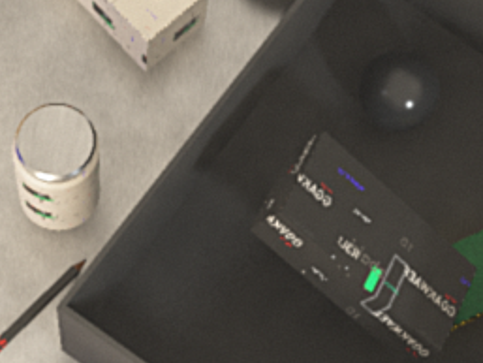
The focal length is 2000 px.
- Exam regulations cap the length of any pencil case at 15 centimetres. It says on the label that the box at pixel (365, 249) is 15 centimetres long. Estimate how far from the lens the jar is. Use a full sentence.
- The z-distance from the camera to the jar is 125 centimetres.
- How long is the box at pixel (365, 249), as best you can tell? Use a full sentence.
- The span of the box at pixel (365, 249) along its longest direction is 15 centimetres.
